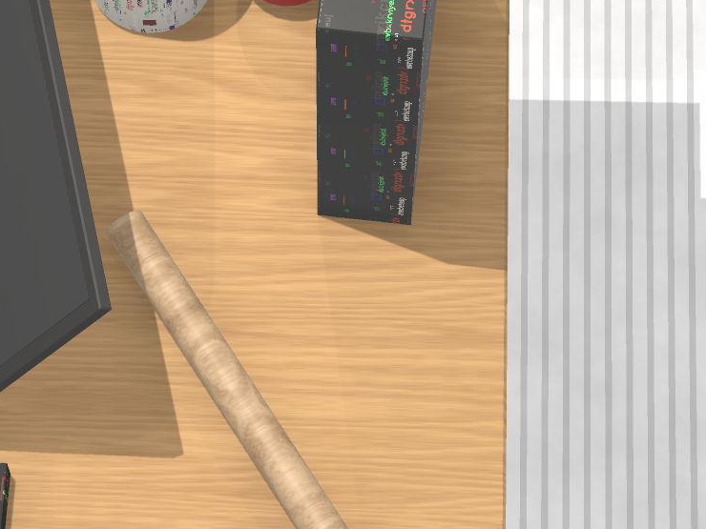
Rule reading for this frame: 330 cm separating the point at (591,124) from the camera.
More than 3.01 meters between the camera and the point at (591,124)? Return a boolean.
True

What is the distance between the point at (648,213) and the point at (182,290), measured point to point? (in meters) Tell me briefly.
A string stretched from the point at (648,213) to the point at (182,290) would measure 0.91 meters.

